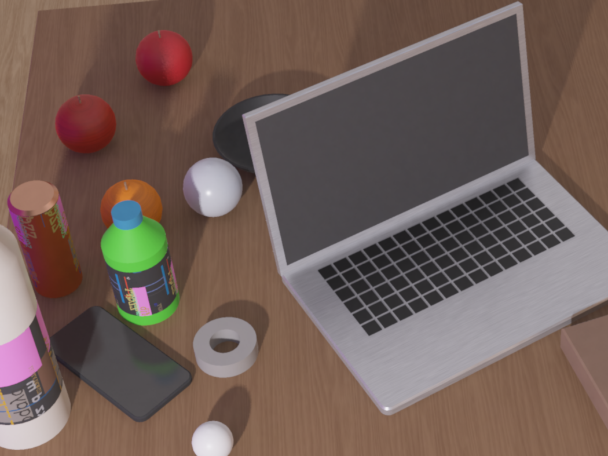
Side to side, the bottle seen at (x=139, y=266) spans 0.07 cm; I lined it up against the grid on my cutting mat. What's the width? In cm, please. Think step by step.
0.07 cm can't be right, so I'll go by the picture.
Distance from the camera ≈ 150.2 cm
Endpoints: (107, 270), (170, 254)
Apparent size = √((170 - 107)² + (270 - 254)²) = 65 px
Focal length ≈ 1450 px
True size = distance from the camera · apparent size / focal length = 150.2 · 65 / 1450 = 6.7 cm
